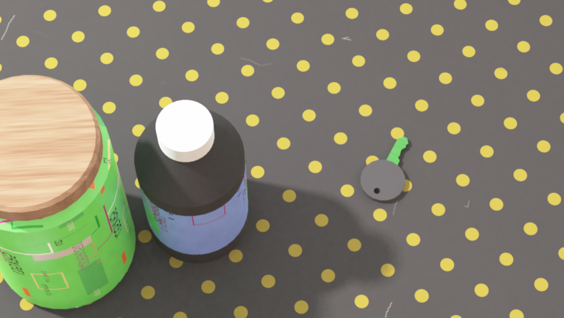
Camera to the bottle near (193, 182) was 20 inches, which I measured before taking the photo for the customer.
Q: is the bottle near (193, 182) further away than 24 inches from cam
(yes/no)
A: no
